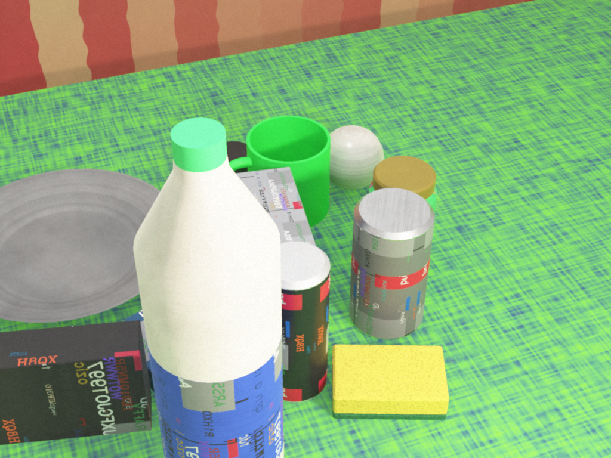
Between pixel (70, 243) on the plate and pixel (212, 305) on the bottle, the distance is 41.2 cm.
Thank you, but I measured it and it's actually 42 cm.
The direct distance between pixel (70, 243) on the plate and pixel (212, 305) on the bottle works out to 42 cm.
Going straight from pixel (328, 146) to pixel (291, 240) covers 14.3 cm.
